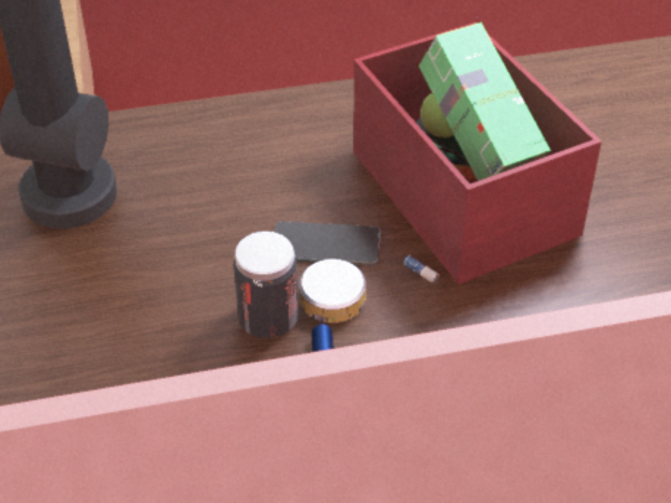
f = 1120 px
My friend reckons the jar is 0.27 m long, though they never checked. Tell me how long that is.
0.13 m

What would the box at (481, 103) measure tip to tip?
0.2 m

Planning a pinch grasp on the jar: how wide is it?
0.07 m

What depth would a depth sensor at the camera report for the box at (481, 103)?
1.43 m

